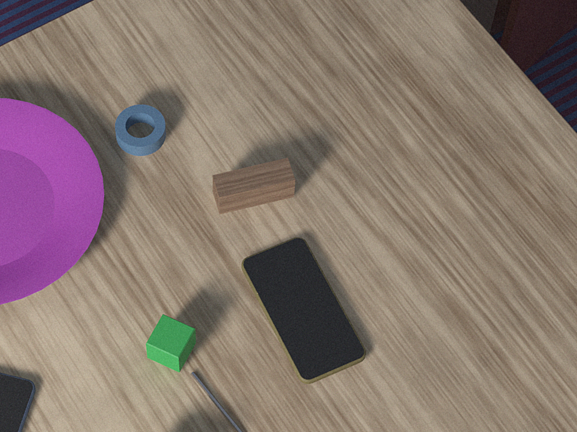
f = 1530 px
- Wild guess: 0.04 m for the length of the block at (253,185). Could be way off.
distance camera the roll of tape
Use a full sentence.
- The camera sees the roll of tape at a depth of 1.67 m.
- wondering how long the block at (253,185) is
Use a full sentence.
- The longest visible dimension of the block at (253,185) is 0.09 m.
